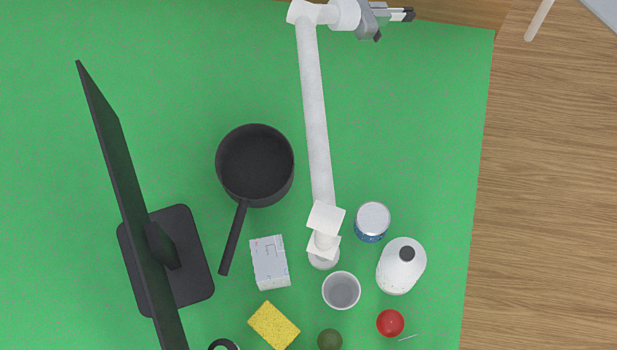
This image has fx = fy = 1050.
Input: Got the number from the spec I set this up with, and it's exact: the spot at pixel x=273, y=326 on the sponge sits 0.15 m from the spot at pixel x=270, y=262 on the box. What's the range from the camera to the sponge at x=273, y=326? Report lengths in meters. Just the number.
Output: 2
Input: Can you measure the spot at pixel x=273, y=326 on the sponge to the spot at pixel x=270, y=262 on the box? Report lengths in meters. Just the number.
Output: 0.15
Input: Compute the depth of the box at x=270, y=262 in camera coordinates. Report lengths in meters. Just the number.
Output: 1.92
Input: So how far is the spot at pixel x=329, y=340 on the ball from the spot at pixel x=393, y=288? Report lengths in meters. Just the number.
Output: 0.16
